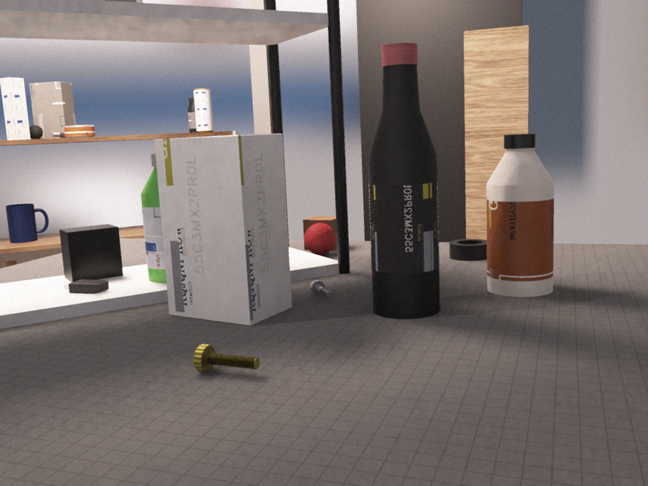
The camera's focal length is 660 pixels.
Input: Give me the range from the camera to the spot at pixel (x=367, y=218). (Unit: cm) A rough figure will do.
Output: about 298 cm
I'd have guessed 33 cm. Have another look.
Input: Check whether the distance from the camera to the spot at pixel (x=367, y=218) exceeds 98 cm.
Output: yes
